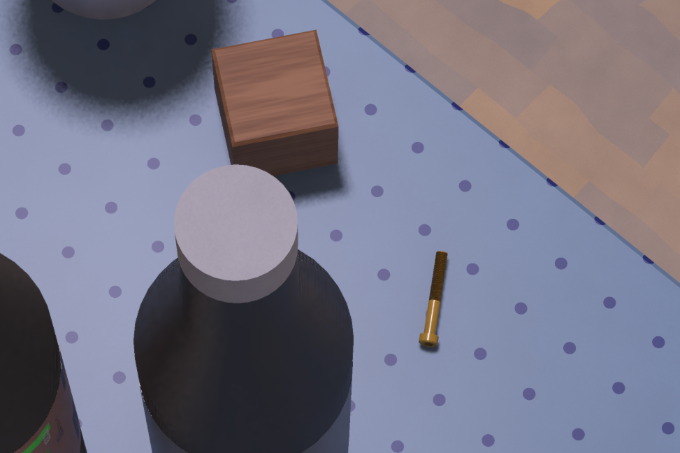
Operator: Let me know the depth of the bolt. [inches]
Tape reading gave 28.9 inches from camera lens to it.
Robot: 28.9 inches
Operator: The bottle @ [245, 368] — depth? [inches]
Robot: approx. 23.2 inches
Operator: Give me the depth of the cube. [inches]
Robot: approx. 28.5 inches
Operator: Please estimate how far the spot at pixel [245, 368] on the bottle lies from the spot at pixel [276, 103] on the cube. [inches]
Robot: approx. 5.8 inches
